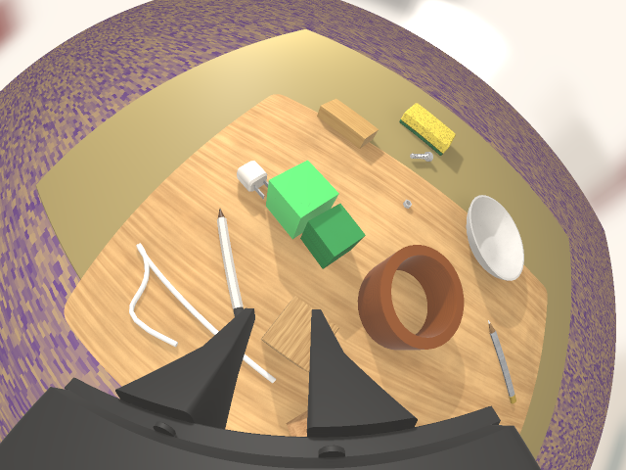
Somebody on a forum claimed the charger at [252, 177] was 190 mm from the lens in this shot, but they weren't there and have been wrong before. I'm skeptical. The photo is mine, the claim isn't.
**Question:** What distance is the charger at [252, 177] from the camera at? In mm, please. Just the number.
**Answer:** 242

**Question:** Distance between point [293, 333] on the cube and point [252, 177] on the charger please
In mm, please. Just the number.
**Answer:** 155

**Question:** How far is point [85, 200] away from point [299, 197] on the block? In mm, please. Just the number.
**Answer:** 259

